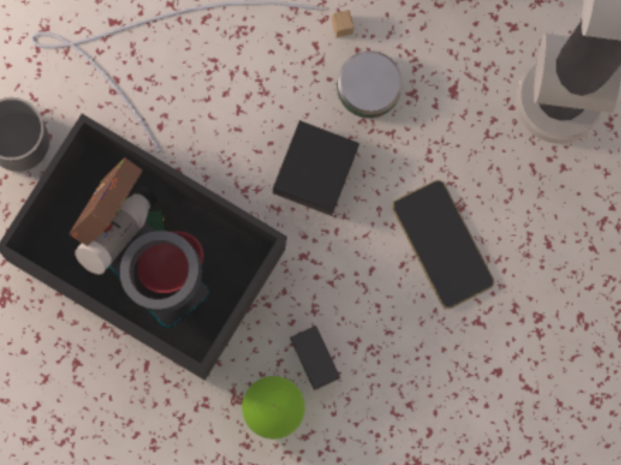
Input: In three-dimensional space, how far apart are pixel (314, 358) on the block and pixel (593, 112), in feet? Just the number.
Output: 1.6
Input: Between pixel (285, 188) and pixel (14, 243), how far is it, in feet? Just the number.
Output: 1.1
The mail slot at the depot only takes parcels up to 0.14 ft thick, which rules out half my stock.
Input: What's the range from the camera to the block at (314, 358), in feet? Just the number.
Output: 9
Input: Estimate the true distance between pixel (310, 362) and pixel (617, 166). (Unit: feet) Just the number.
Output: 1.6
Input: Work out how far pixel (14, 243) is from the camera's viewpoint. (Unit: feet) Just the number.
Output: 8.8
